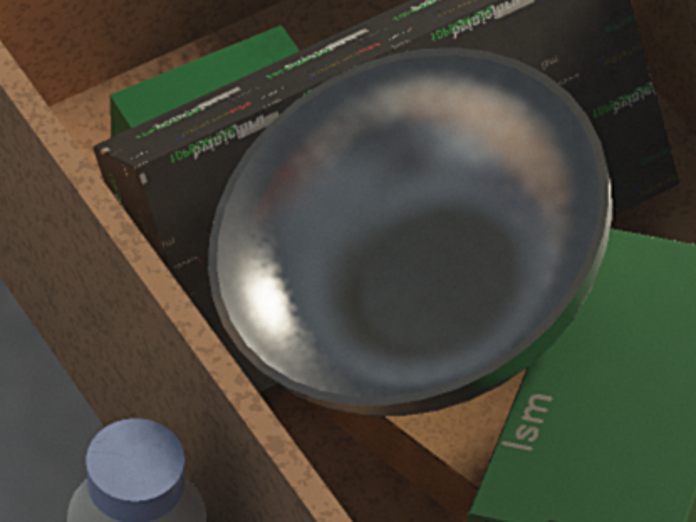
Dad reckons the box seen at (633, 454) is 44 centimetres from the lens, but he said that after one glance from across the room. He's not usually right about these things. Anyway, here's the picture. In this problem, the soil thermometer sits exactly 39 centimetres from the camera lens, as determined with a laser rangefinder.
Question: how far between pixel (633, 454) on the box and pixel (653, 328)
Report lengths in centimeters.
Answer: About 5 cm

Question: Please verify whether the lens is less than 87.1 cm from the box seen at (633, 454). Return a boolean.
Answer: False

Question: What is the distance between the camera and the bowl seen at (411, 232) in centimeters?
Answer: About 113.9 cm

